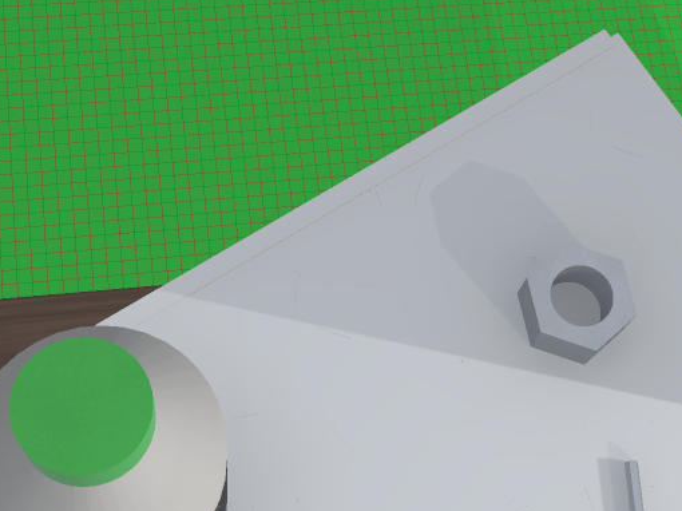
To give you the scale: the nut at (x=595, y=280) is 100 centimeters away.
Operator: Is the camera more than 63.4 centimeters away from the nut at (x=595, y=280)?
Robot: yep
